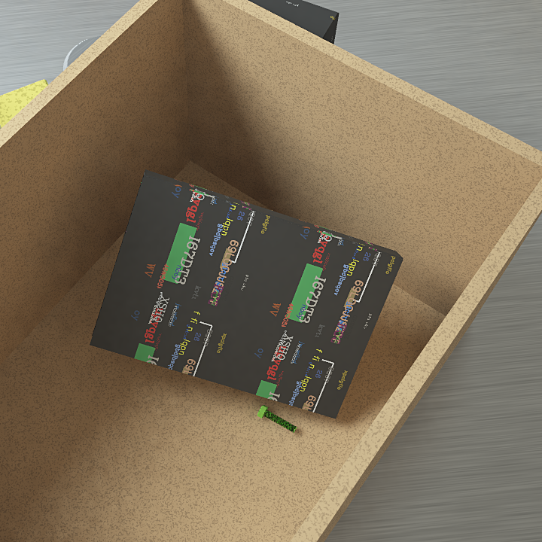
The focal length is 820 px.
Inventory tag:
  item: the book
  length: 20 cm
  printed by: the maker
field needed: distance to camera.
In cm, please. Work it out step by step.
Real span = 20.0 cm (given)
Opposite edges: (117, 257), (369, 339)
Apparent span = √((369 − 117)² + (339 − 257)²) = 265 px
Distance = focal length × real span ÷ apparent span = 820 × 20.0 ÷ 265 = 61.9 cm
